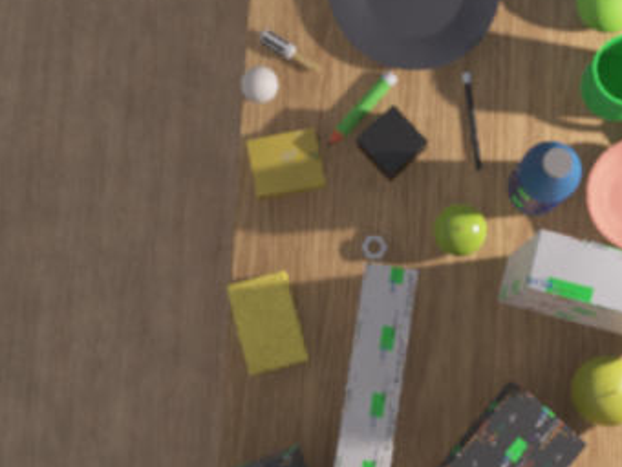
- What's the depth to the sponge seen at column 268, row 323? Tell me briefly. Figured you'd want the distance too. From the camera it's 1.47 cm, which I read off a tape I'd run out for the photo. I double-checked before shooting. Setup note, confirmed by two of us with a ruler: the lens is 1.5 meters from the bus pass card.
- 1.47 cm can't be right. It looks like about 1.47 meters.
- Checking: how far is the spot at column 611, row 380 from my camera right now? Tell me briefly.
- It's about 1.4 meters away.
